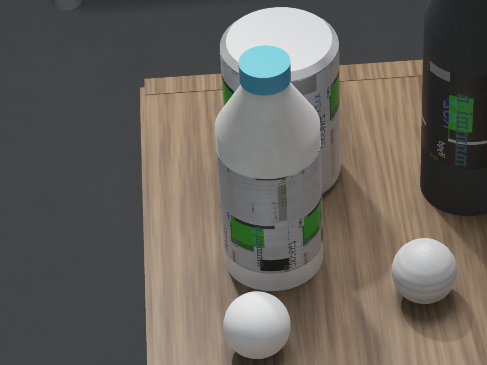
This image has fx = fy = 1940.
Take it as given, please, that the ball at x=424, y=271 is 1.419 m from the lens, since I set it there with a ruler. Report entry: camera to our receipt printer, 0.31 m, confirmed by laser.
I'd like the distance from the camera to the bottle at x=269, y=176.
1.389 m.

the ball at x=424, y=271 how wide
0.048 m.

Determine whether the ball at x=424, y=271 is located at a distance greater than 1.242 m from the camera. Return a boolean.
True

